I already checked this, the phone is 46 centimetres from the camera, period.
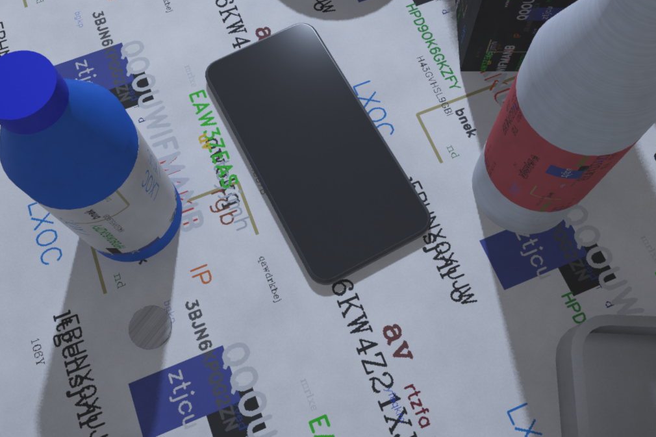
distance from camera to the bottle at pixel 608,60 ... 27.8 centimetres
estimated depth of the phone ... 46 centimetres
